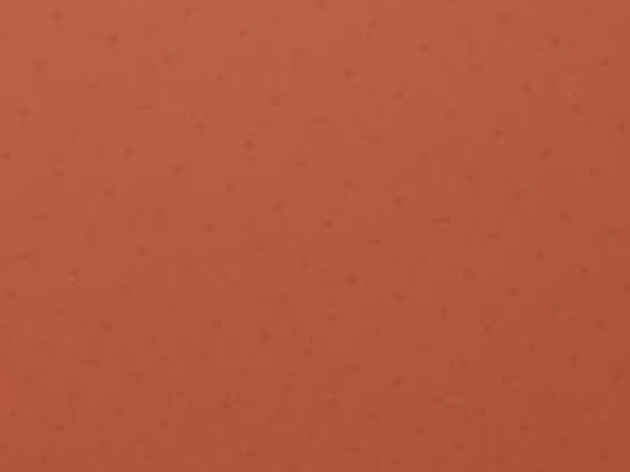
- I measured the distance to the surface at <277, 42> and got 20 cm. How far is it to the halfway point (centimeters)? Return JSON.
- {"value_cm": 10}
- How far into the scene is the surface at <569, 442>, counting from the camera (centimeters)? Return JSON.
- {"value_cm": 25.5}
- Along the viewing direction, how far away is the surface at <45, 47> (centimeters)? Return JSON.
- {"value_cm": 19.9}
